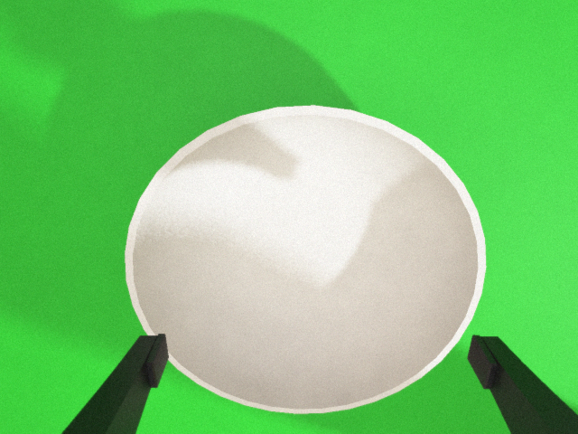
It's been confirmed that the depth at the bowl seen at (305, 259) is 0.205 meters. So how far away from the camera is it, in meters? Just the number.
0.205
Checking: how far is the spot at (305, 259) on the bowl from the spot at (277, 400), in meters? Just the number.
0.068
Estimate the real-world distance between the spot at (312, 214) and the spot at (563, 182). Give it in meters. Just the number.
0.117
